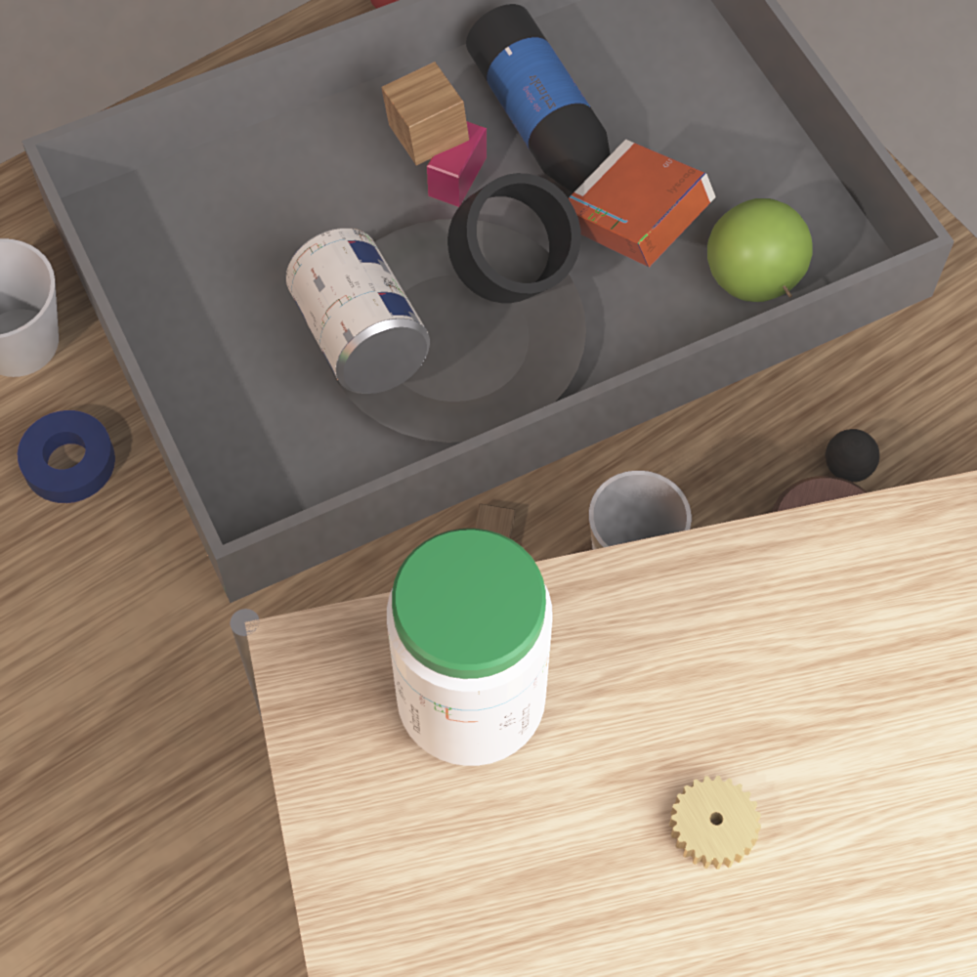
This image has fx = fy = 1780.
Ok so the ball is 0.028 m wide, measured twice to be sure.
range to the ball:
0.957 m
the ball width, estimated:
0.028 m
